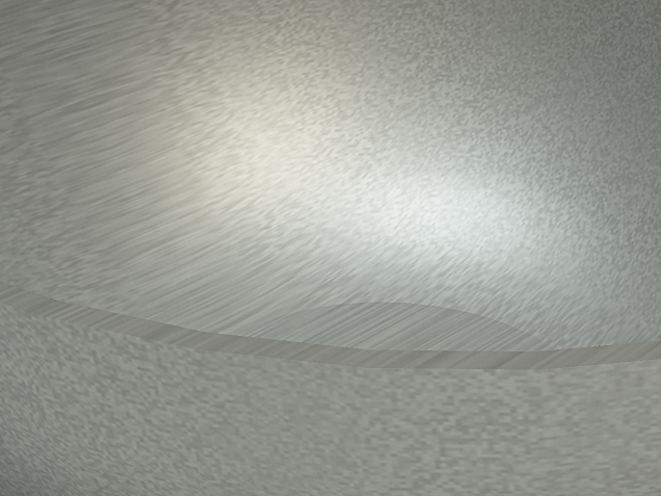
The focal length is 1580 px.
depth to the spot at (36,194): 27.5 cm
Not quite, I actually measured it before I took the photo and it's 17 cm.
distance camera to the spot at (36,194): 17 cm
